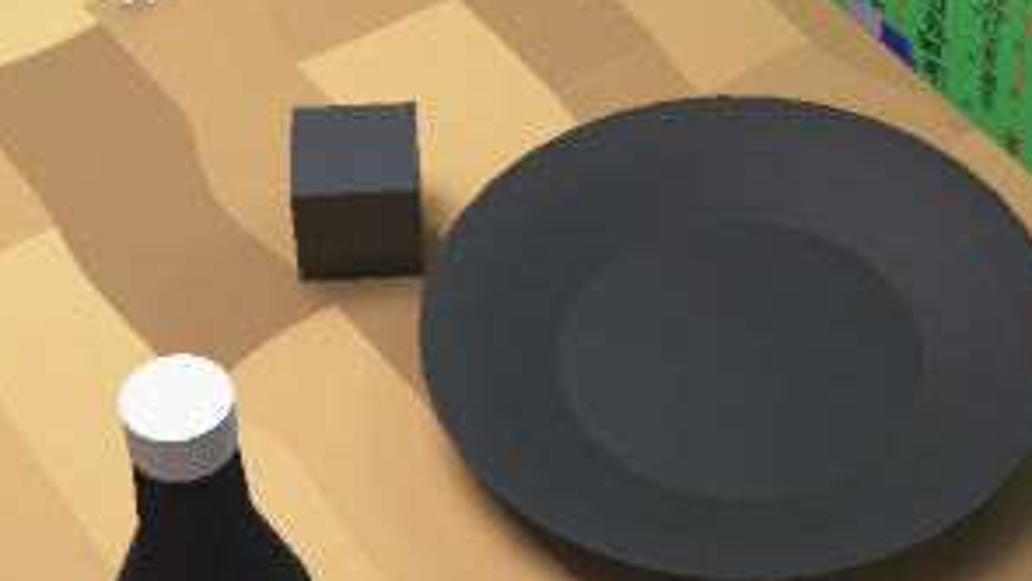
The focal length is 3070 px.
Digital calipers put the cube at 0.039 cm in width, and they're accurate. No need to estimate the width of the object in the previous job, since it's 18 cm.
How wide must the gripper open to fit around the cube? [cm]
That 0.039 cm doesn't fit this picture. I'd estimate 4.8 cm.
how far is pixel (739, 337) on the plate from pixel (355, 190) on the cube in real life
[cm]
~15.3 cm
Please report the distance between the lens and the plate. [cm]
Its depth is about 114.3 cm.
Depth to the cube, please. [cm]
Estimated at 113.3 cm.
